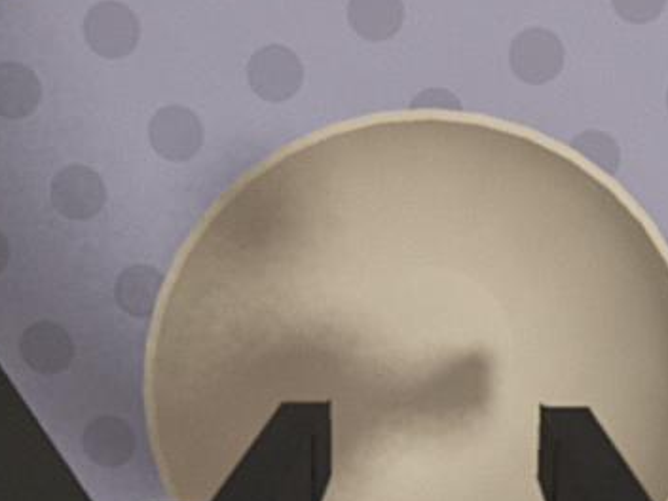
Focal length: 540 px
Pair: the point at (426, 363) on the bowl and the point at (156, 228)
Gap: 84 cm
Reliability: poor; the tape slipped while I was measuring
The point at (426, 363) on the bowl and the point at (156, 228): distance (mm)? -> 121 mm
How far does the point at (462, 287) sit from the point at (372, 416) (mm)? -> 64 mm
